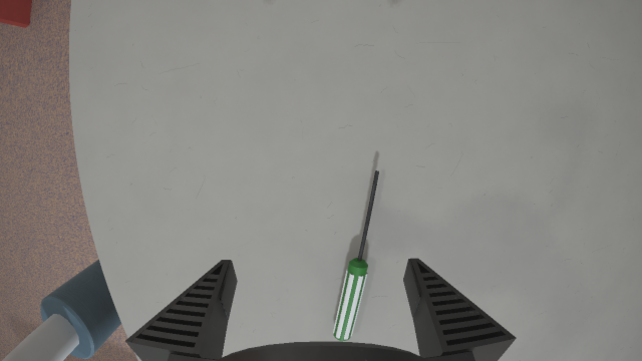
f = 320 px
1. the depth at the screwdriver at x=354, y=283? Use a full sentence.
The distance from the camera to the screwdriver at x=354, y=283 is 238 millimeters.
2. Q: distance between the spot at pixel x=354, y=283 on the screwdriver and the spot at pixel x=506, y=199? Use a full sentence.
A straight line from the spot at pixel x=354, y=283 on the screwdriver to the spot at pixel x=506, y=199 would be 147 millimeters long.
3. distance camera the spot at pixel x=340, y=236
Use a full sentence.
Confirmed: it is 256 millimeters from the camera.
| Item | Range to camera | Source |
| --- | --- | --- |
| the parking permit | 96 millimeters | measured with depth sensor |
The camera is separated from the spot at pixel x=340, y=236 by 256 millimeters.
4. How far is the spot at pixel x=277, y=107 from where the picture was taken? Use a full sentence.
The camera depth at the spot at pixel x=277, y=107 is 237 millimeters.
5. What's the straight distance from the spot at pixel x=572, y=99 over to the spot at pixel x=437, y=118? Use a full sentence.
A straight line from the spot at pixel x=572, y=99 to the spot at pixel x=437, y=118 would be 151 millimeters long.
